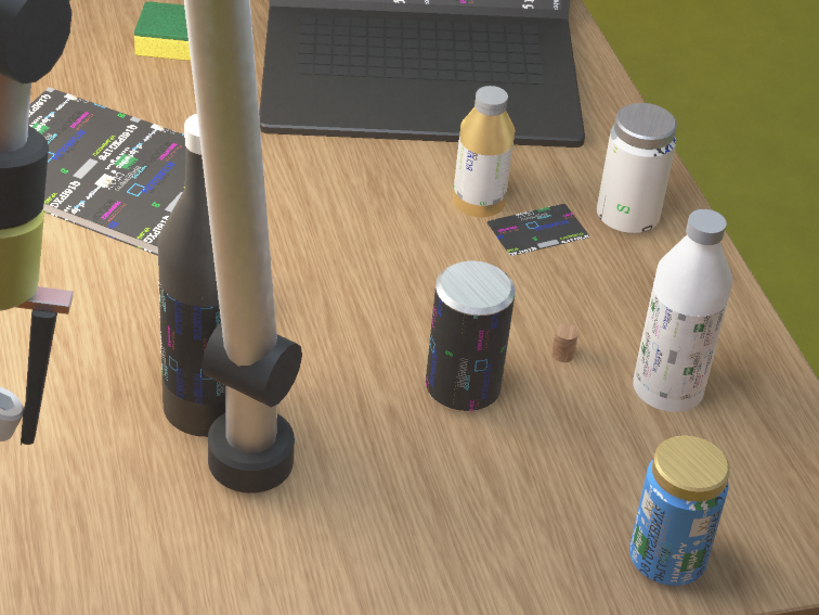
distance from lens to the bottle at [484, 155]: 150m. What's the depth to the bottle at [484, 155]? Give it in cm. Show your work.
150m can't be right, so I'll go by the picture.
Real size ~ 5.0 cm
Edge pixels: (459, 148), (511, 154)
Apparent size = sqrt((511 - 459)**2 + (154 - 148)**2) = 52 px
Focal length ~ 1730 px
Depth = focal length * real size / apparent size = 1730 * 5.0 / 52 = 166.3 cm
